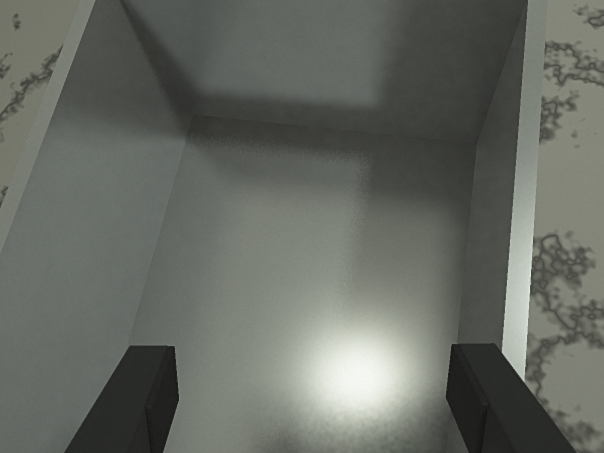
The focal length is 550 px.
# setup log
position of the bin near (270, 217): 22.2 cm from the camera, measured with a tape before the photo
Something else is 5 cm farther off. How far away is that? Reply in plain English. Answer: That comes to 27.2 cm.
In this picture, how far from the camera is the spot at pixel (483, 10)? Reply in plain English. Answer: 15.1 cm from the camera.
